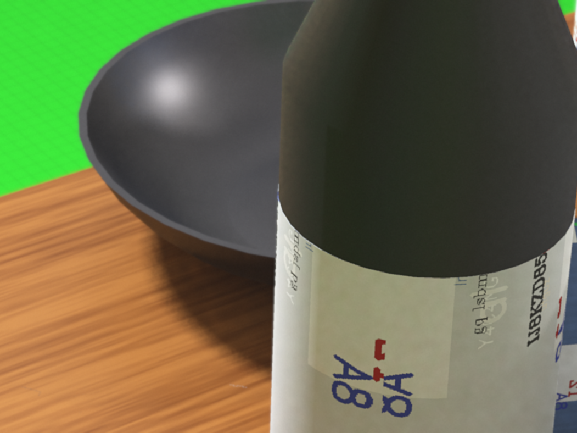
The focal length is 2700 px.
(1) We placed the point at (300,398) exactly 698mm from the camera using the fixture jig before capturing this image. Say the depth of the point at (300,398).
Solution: 698mm
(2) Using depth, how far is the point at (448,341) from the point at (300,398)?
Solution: about 49mm
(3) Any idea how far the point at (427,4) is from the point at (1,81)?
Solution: about 2062mm
